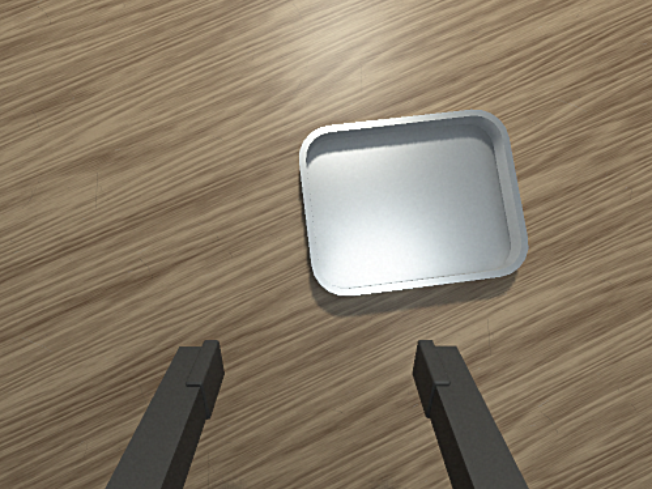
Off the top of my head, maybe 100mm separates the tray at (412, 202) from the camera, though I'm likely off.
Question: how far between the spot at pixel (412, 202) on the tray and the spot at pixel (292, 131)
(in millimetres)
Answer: around 87mm

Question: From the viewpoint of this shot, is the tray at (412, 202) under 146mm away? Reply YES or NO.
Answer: NO

